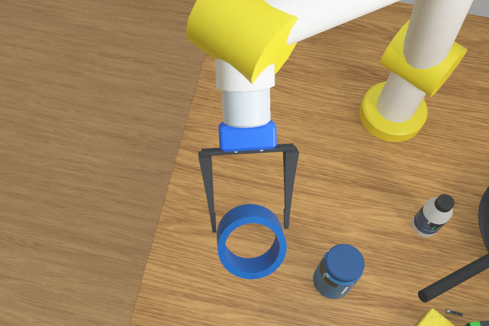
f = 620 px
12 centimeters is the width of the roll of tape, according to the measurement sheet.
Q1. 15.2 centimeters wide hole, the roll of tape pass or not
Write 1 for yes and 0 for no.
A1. 1

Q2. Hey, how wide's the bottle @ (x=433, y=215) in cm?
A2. 6.1 centimeters

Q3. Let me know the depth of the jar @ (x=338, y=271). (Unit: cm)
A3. 130.3 centimeters

